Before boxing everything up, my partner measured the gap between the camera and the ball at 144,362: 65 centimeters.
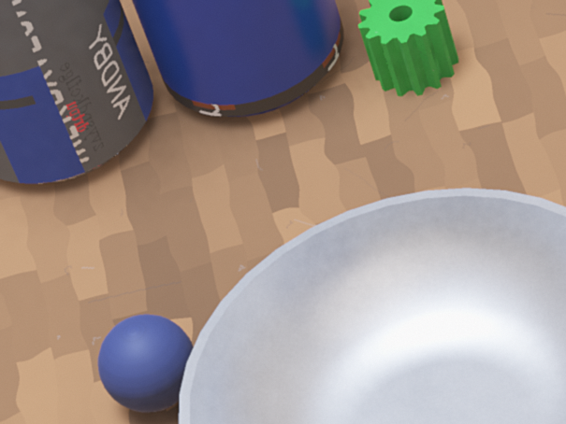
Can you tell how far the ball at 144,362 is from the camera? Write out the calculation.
Distance from the camera ≈ 65.0 cm (given)
There's nothing to calculate: the depth is 65.0 cm.
